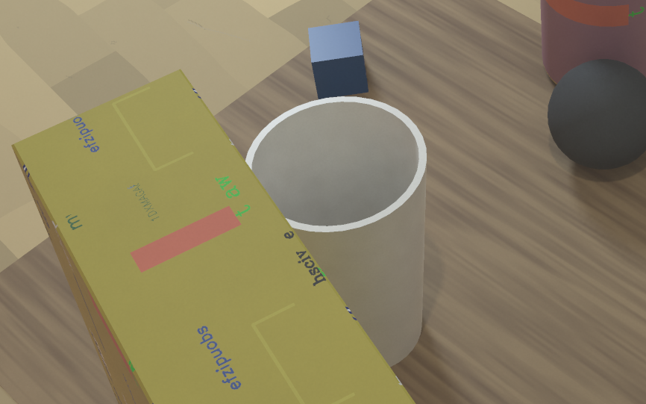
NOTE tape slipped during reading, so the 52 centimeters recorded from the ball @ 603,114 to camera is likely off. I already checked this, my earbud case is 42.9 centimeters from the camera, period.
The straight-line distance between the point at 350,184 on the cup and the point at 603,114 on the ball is 12.3 centimeters.
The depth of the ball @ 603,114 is 65.7 centimeters.
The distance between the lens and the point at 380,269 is 57.5 centimeters.
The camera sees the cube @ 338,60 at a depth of 73.2 centimeters.
